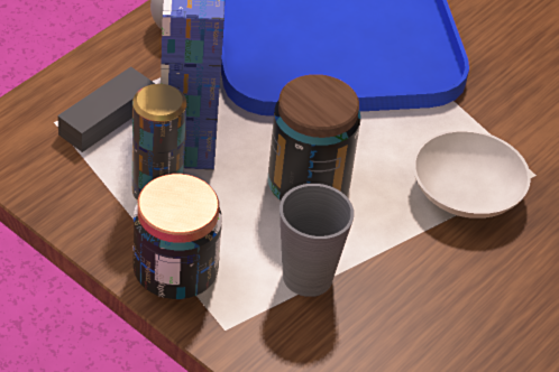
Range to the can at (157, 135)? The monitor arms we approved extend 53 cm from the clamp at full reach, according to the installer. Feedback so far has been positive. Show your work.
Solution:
Actual size ≈ 5.1 cm
Edge pixels: (133, 142), (185, 142)
Apparent size = 185 - 133 = 52 px
Focal length ≈ 1520 px
Depth = focal length · actual size / apparent size = 1520 · 5.1 / 52 = 149.1 cm
